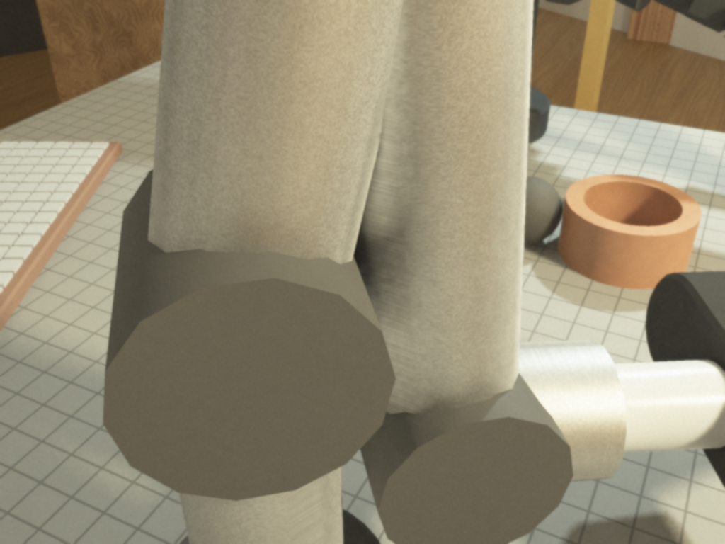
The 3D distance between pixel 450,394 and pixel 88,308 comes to 37.2 cm.
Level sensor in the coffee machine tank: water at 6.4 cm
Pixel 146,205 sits 24 cm from the camera.
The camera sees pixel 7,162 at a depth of 73.7 cm.
